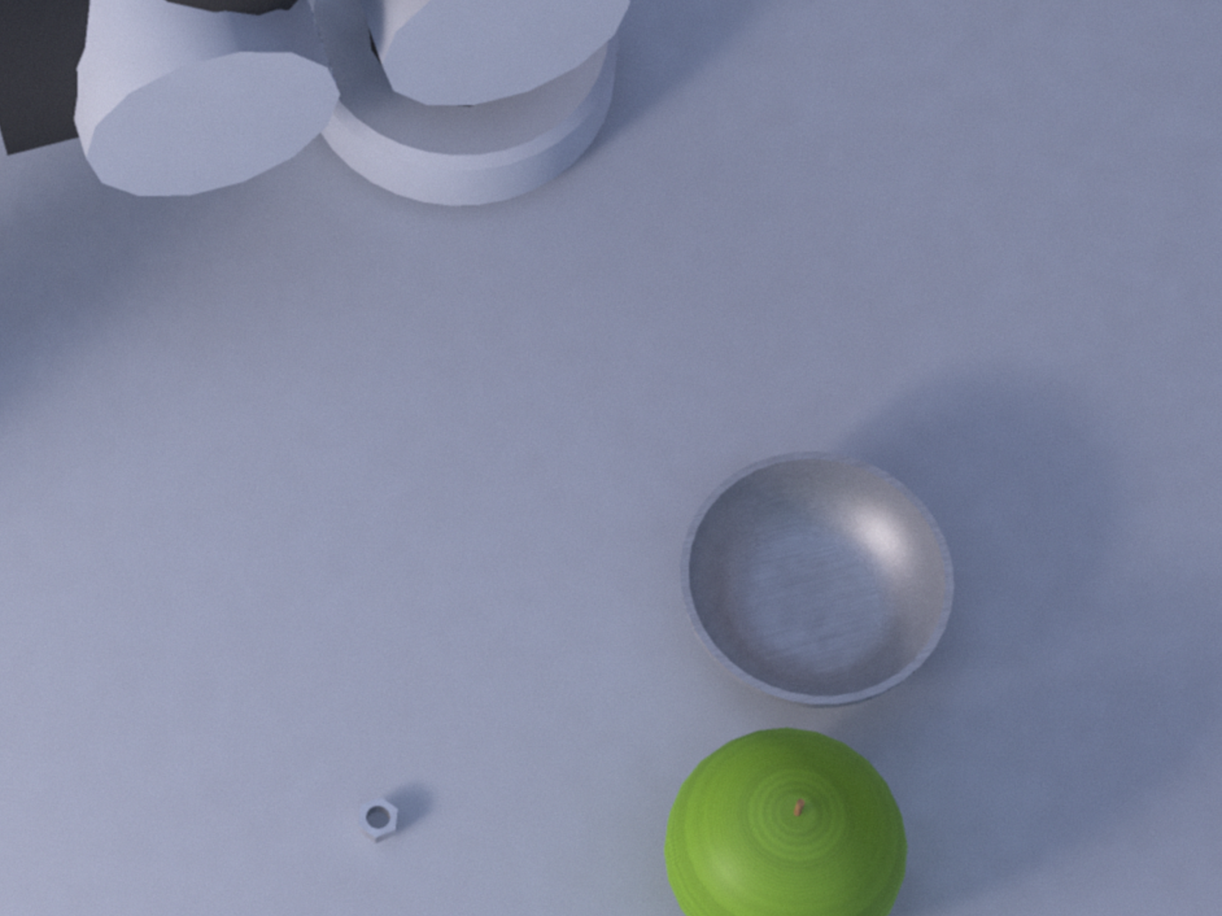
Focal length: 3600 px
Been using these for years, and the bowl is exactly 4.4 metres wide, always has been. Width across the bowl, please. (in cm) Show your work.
4.4 metres can't be right, so I'll go by the picture.
Depth ≈ 126.0 cm
Edge pixels: (681, 579), (952, 579)
Size in pixels = 952 - 681 = 271 px
Real size = depth * size in pixels / focal length = 126.0 * 271 / 3600 = 9.5 cm
